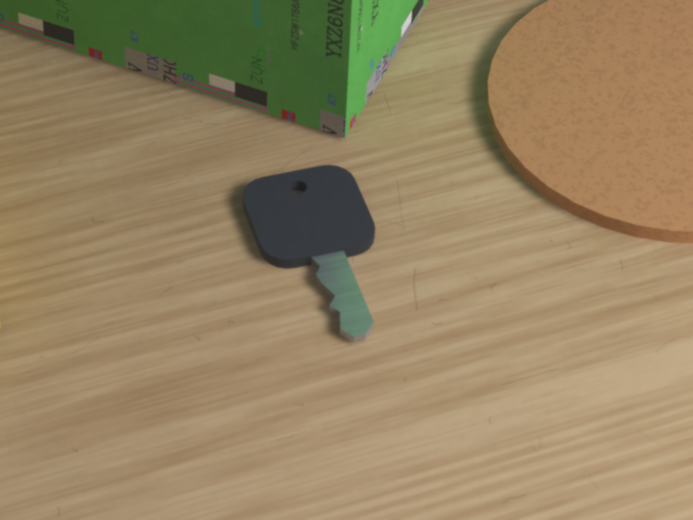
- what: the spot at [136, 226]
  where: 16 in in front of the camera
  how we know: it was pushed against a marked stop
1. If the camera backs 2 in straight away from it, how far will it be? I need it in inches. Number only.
18
